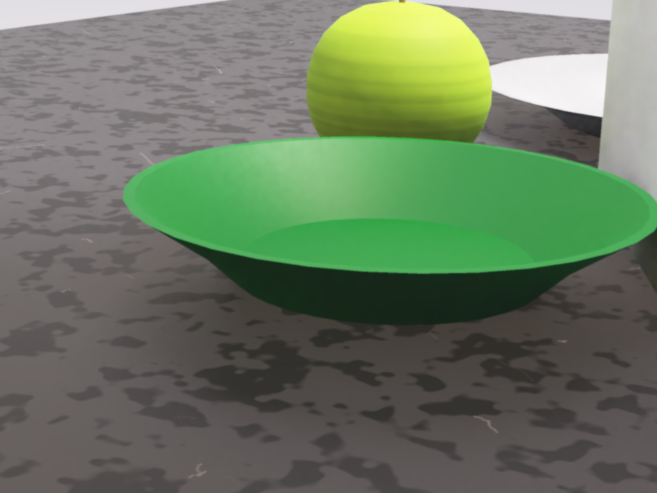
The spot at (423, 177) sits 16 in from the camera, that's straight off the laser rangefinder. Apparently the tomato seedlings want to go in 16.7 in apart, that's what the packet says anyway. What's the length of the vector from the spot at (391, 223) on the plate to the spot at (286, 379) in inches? 4.6 in
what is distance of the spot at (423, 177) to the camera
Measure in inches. 16 in
